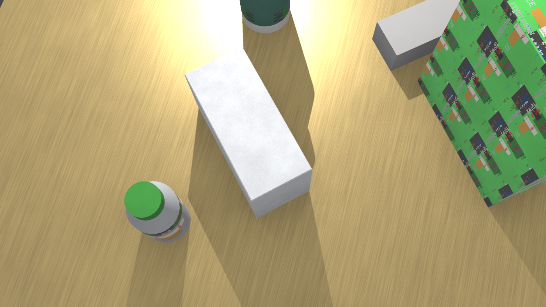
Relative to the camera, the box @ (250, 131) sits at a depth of 485 millimetres.
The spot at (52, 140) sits 577 millimetres from the camera.
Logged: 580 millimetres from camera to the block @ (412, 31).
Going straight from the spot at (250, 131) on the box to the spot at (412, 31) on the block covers 209 millimetres.
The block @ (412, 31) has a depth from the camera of 580 millimetres.
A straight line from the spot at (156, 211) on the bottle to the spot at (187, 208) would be 99 millimetres long.
